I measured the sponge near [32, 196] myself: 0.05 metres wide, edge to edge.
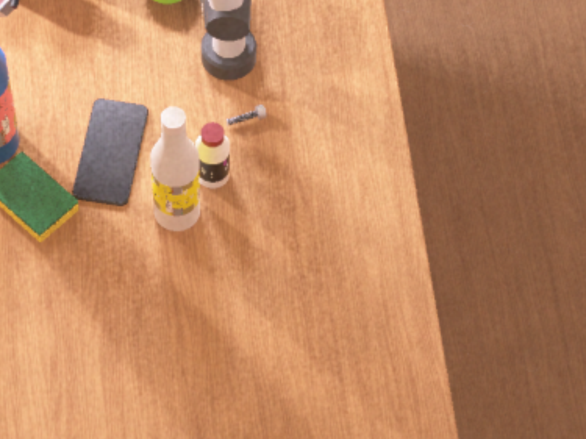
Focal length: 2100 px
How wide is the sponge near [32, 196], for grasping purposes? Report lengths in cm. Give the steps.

Actual size ≈ 5.0 cm (from the question)
Answer: 5.0 cm
